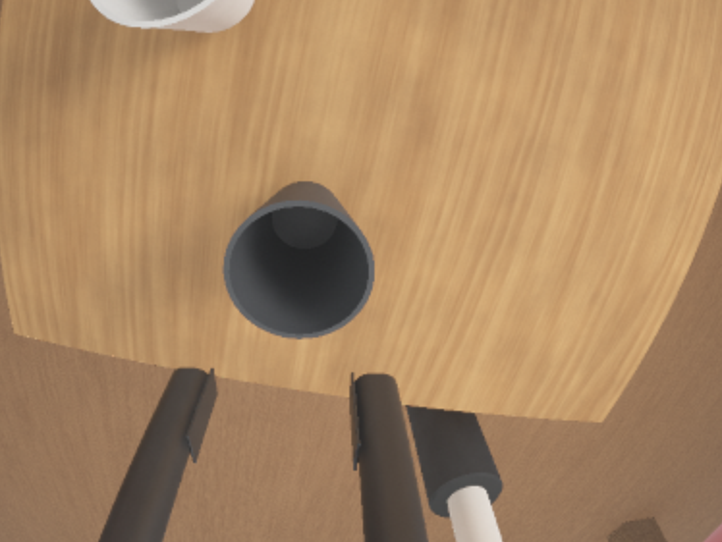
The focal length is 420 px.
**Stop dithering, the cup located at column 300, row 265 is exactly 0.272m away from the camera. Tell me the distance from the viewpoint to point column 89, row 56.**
0.221m from the camera.

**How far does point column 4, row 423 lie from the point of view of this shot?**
The depth is 1.207m.

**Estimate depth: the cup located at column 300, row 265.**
Based on your figure, 0.272m.

